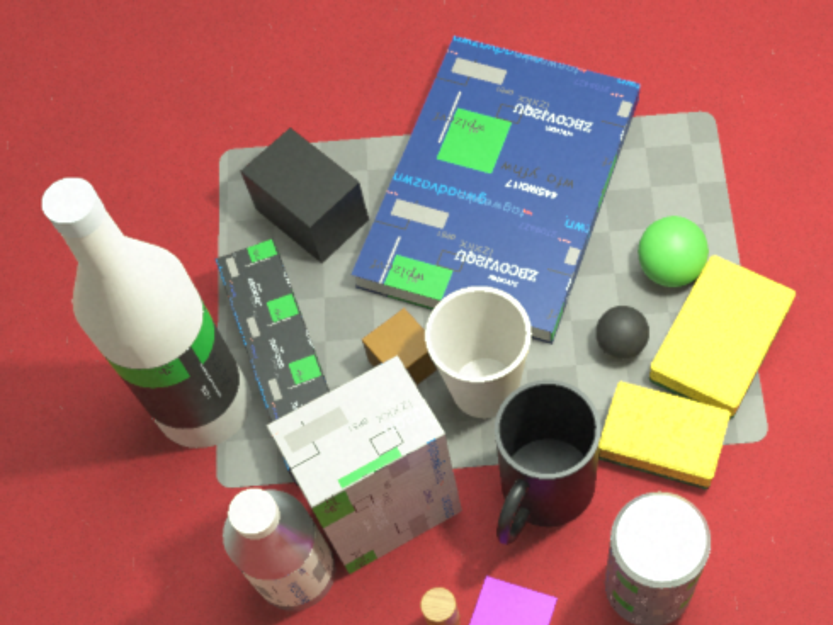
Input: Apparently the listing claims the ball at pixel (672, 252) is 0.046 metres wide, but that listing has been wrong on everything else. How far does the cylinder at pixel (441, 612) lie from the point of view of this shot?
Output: ~0.889 metres
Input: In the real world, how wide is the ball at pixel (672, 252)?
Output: ~0.055 metres
